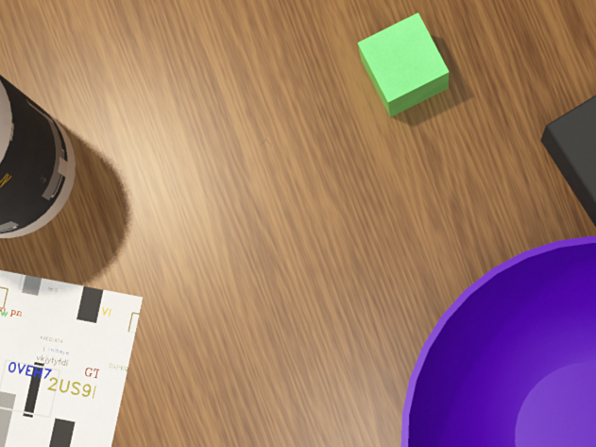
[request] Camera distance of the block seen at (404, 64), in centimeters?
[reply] approximately 65.1 centimetres
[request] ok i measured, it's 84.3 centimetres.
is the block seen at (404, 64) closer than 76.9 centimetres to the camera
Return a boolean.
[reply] false
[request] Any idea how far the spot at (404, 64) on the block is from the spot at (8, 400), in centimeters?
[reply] approximately 32.2 centimetres
